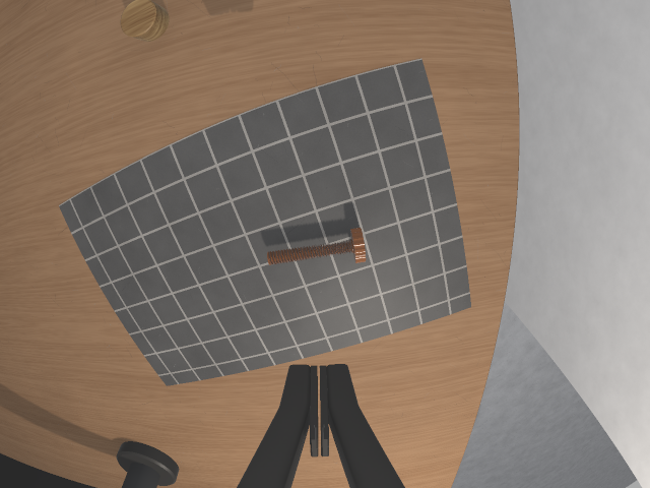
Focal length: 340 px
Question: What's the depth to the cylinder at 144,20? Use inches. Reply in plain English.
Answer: Along the camera's viewing axis, the cylinder at 144,20 is 6.2 inches out.

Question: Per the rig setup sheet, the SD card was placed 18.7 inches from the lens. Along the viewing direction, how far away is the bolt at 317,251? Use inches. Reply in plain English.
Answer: Relative to the camera, the bolt at 317,251 sits at a depth of 9 inches.

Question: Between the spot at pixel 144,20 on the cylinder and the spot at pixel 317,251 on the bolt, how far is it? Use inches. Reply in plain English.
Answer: Measured in 3D, the distance from the spot at pixel 317,251 on the bolt to the spot at pixel 144,20 on the cylinder is 7.6 inches.

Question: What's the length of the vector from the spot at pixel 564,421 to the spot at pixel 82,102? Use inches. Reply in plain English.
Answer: As the crow flies, the spot at pixel 564,421 to the spot at pixel 82,102 is 86.5 inches.

